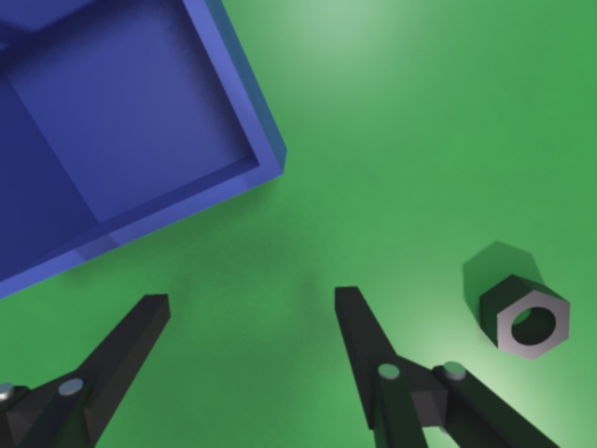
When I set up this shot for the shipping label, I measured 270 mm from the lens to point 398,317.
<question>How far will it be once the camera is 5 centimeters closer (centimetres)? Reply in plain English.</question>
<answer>It works out to 22 centimeters.</answer>
